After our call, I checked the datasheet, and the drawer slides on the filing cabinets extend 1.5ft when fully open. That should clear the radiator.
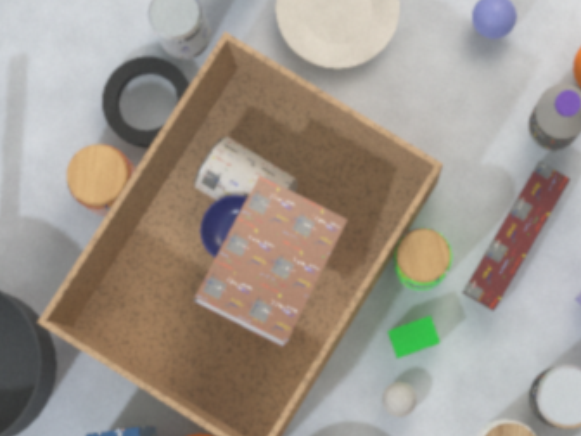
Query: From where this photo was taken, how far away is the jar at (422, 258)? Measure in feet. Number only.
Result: 6.4
